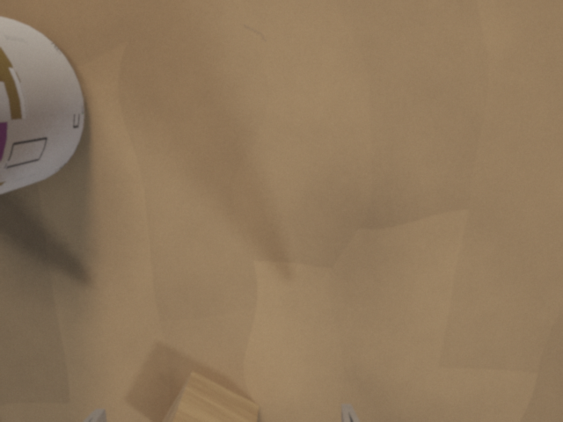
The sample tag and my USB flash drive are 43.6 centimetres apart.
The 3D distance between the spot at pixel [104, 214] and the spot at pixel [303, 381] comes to 9.6 centimetres.
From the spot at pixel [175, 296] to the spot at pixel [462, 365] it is 10.9 centimetres.
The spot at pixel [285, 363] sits 17.6 centimetres from the camera.
